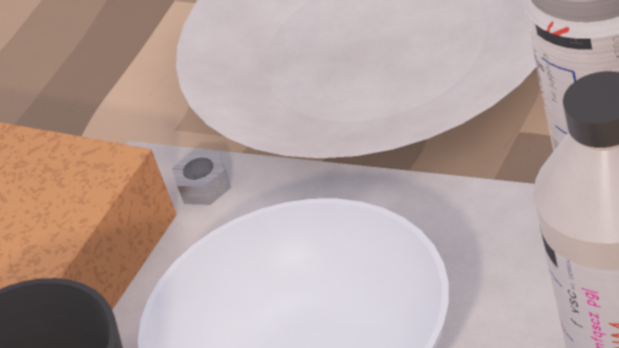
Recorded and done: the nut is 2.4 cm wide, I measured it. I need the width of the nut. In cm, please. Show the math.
Actual size ≈ 2.4 cm, as given
No estimate is needed, so the answer is 2.4 cm.
